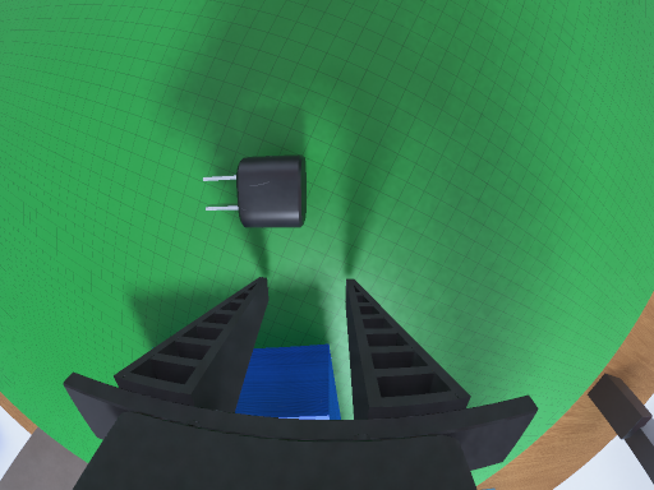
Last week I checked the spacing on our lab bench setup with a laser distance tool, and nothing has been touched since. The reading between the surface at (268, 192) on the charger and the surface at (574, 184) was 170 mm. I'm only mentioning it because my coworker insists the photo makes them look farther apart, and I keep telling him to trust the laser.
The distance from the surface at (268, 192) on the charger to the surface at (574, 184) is 170 mm.
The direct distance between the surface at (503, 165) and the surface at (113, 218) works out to 214 mm.
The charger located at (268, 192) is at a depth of 102 mm.
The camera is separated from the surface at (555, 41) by 96 mm.
